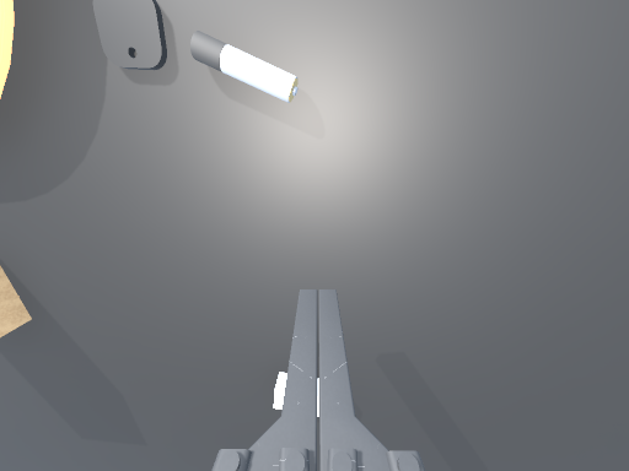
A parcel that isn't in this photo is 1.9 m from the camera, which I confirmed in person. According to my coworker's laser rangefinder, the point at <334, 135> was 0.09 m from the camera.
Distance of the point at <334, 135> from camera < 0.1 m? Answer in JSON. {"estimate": true}
